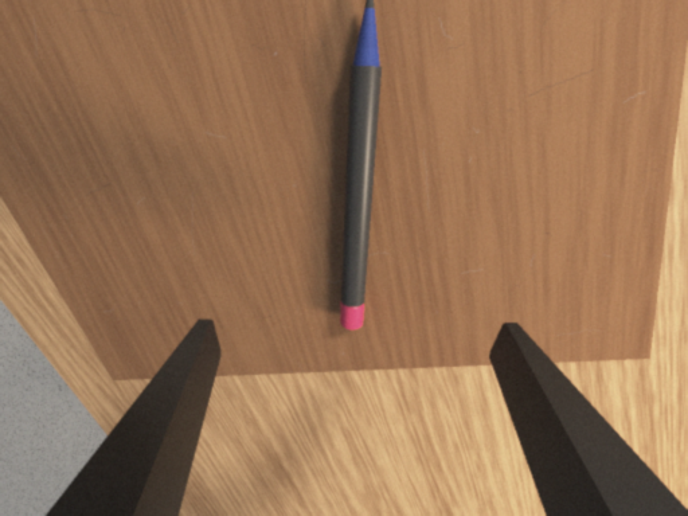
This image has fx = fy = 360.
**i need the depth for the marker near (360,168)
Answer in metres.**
0.154 m

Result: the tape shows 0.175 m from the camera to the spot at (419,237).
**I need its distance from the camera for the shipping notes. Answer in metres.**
0.175 m

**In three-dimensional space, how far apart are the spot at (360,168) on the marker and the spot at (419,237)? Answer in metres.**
0.046 m

